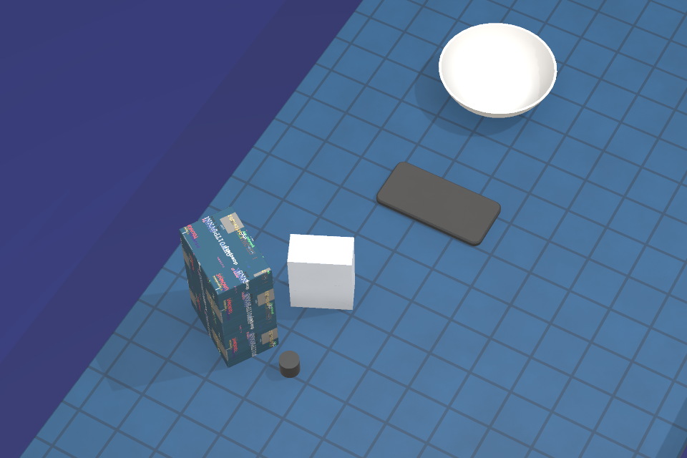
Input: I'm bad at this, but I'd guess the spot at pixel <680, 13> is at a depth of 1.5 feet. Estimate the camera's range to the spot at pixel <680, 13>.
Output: Maybe 7.2 feet.
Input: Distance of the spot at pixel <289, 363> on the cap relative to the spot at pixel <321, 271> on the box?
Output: Somewhere around 0.4 feet.
